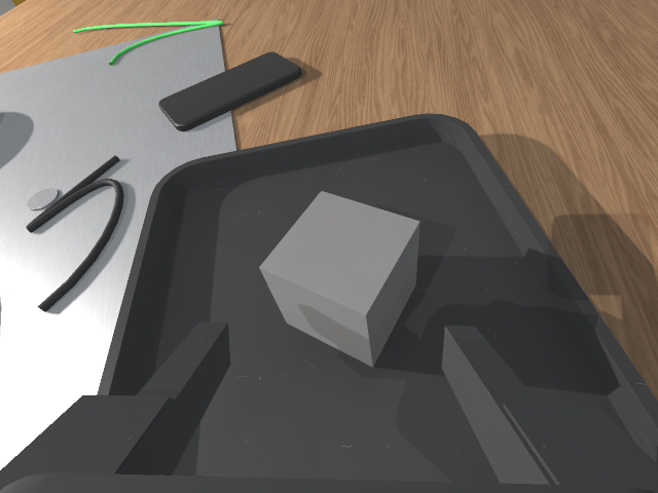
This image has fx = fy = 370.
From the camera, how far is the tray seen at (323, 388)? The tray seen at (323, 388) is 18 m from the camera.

About 17.8 cm, going by the photo. Is 18 m a typo?

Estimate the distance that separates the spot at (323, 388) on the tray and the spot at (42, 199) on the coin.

29.3 cm

